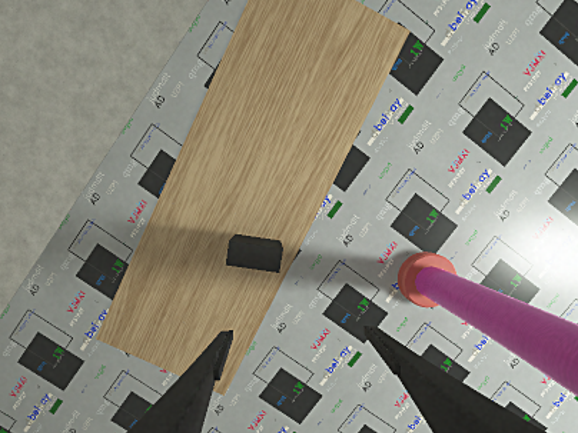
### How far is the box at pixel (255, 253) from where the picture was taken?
about 397 millimetres

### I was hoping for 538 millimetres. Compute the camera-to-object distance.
about 397 millimetres

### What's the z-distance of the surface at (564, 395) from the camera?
about 537 millimetres

